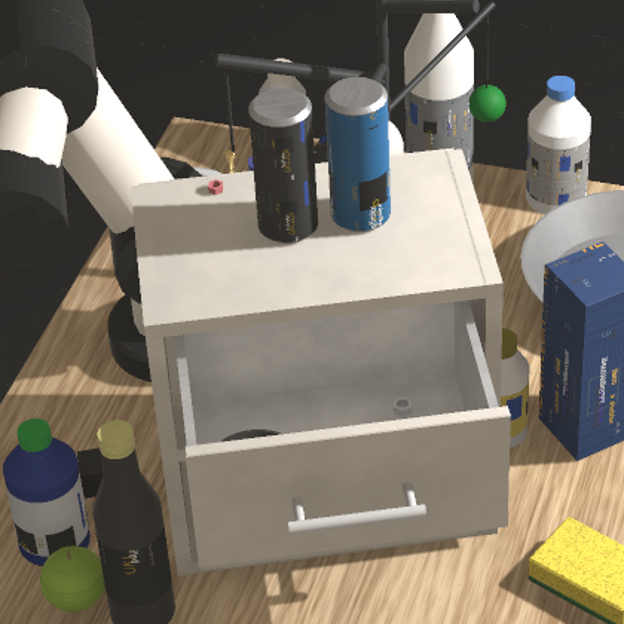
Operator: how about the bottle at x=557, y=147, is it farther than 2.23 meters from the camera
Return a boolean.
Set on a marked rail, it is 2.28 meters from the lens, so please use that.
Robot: true
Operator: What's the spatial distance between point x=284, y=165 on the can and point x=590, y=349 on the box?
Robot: 0.39 meters
